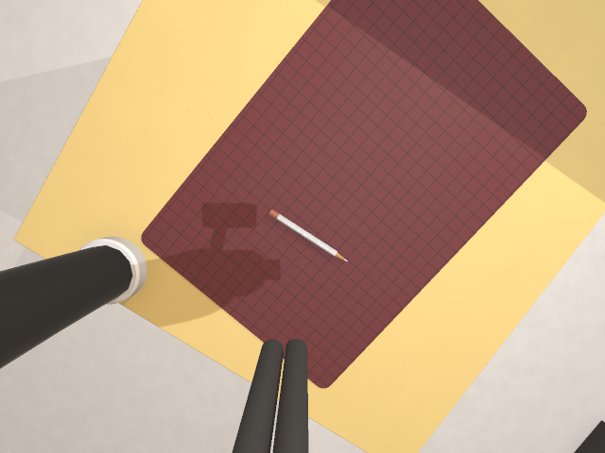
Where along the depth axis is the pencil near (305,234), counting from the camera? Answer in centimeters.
38.8 cm.
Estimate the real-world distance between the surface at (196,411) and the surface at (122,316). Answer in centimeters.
52.1 cm.
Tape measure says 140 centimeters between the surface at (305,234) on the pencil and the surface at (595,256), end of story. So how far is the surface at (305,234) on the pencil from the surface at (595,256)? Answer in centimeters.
140 cm.
